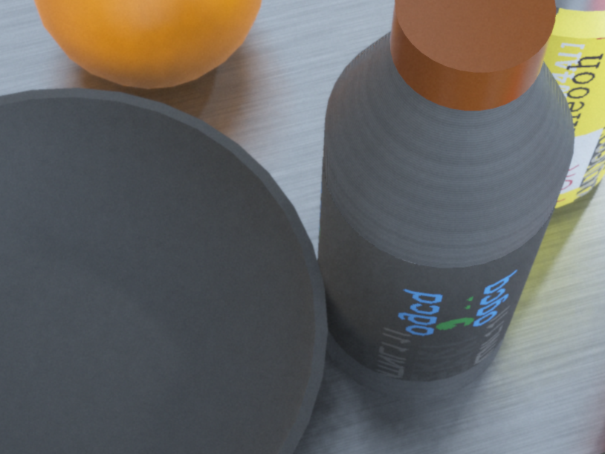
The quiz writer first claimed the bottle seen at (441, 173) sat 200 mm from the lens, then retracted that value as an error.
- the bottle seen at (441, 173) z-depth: 259 mm
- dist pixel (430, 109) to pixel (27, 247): 159 mm
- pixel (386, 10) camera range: 416 mm
